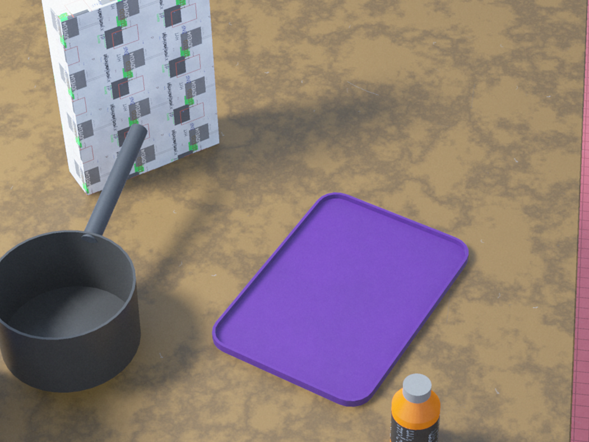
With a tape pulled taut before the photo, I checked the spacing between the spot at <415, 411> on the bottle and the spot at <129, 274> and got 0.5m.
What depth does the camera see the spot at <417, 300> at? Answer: around 2.5m
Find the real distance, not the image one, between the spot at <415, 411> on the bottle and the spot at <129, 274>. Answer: 0.5m
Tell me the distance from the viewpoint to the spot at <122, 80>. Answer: around 2.5m
